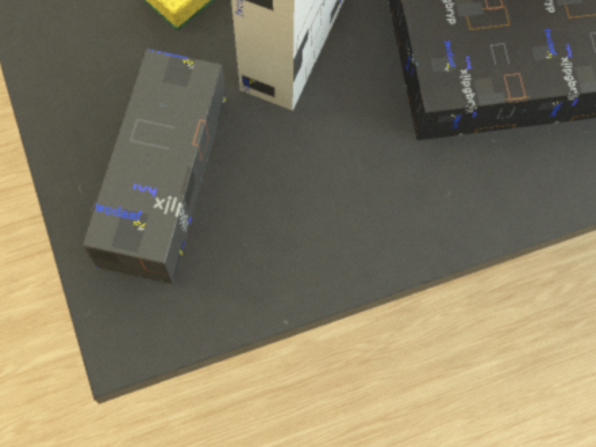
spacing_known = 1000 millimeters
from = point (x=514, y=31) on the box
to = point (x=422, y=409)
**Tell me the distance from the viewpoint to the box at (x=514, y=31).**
approx. 1207 millimeters

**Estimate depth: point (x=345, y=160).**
approx. 1240 millimeters

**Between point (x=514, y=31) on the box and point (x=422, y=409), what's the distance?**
1000 millimeters

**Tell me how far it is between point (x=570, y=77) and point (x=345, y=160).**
approx. 300 millimeters

